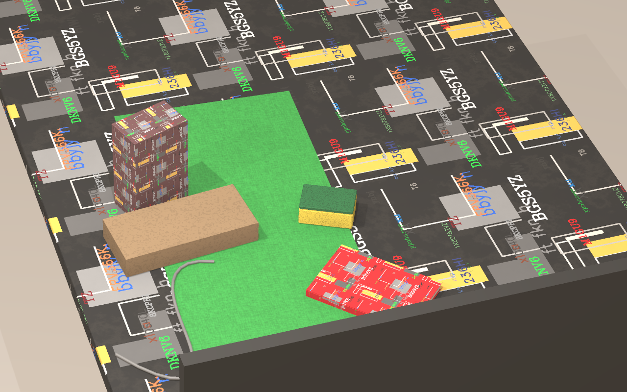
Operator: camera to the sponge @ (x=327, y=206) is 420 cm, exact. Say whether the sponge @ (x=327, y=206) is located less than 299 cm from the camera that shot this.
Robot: No.
